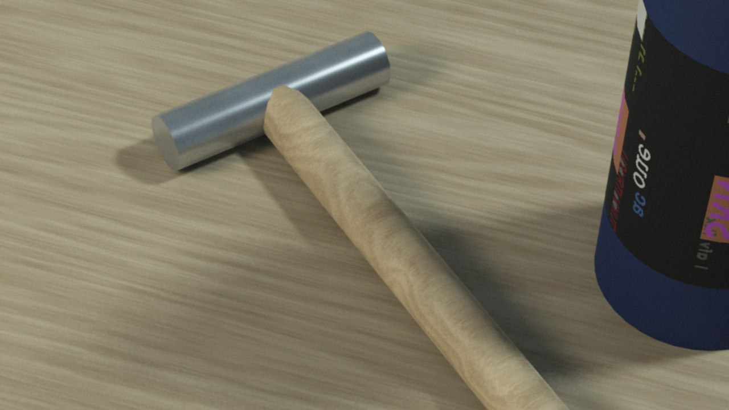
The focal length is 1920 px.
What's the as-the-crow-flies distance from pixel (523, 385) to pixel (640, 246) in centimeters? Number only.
7.6
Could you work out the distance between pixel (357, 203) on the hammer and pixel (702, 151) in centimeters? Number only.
16.4
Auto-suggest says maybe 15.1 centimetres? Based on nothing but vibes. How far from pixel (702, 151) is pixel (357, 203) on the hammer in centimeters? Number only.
16.4
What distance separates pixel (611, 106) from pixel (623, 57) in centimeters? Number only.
3.5
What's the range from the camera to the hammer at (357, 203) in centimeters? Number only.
81.8
